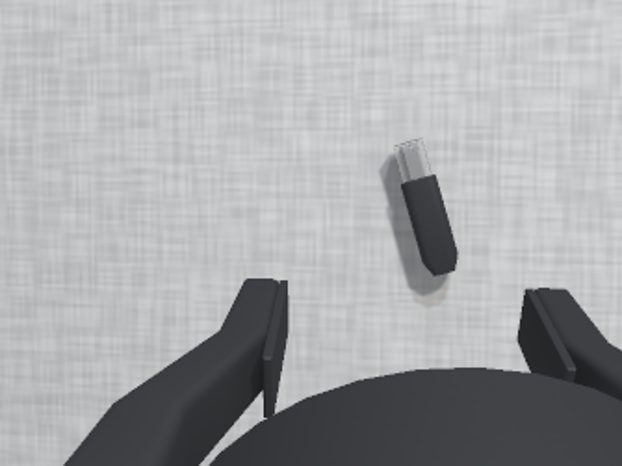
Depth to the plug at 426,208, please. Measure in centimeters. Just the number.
23.1
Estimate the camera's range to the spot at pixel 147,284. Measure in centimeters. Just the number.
26.4
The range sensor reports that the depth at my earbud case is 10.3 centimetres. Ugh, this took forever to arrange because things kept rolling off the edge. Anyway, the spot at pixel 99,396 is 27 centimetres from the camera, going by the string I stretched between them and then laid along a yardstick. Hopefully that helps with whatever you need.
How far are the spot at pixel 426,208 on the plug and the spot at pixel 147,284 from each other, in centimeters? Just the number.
12.2
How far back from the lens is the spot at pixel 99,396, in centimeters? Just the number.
27
